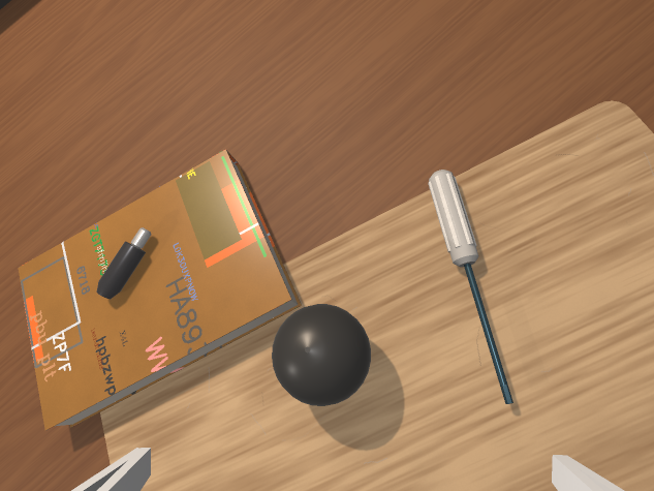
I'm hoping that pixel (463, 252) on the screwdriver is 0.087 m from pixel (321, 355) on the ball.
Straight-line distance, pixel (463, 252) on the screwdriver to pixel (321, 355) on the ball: 0.106 m.
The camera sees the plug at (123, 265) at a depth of 0.289 m.
